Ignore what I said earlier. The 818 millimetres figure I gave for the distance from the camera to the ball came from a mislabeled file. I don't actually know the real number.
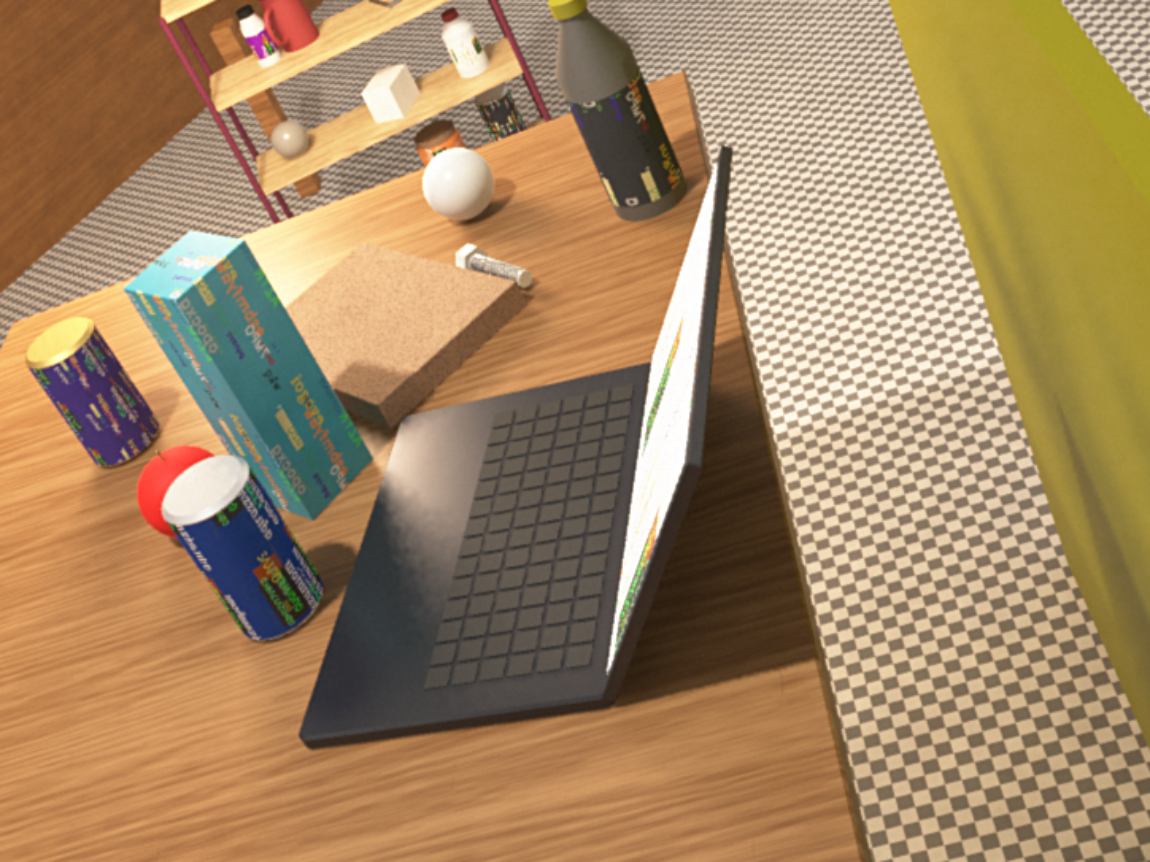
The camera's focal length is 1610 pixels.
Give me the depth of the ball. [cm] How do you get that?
Real size: about 6.4 cm
Endpoints: (423, 184), (493, 184)
Size in the image = 493 - 423 = 70 px
Distance = focal length * real size / size in the image = 1610 * 6.4 / 70 = 147.2 cm
